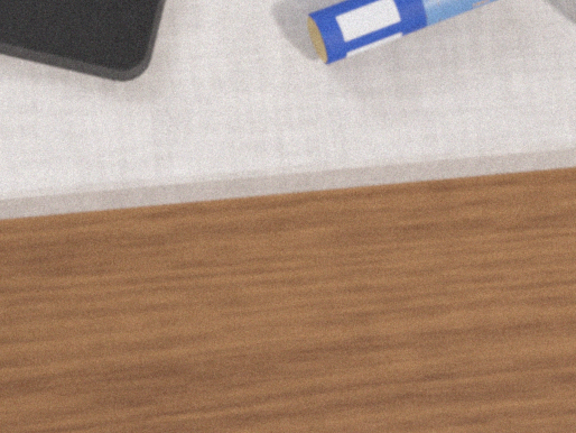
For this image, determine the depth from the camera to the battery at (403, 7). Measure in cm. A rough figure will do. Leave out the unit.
77
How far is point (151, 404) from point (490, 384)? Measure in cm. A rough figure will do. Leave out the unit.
25
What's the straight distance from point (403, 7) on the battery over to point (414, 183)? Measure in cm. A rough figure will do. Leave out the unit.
96
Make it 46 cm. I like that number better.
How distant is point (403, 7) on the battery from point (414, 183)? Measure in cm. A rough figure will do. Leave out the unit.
96
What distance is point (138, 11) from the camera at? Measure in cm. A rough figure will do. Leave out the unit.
77
